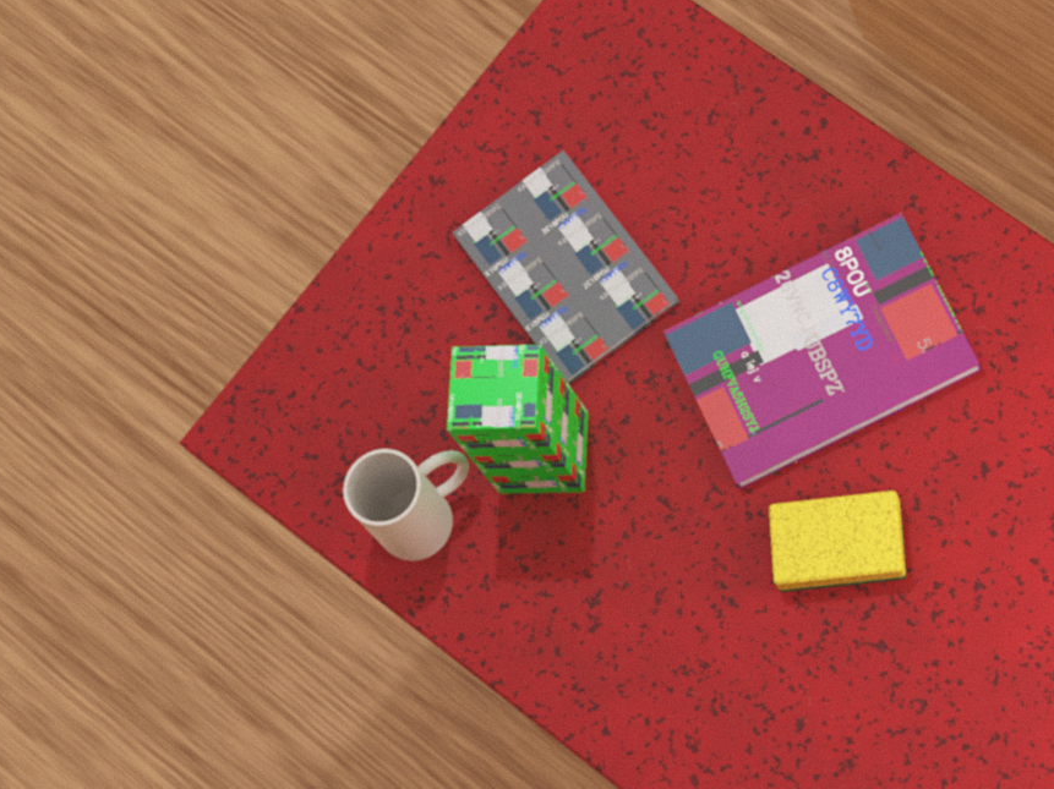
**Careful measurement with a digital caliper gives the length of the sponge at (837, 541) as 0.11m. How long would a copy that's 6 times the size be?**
0.66m

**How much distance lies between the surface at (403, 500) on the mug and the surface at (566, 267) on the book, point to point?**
0.25m

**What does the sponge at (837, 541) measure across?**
0.07m

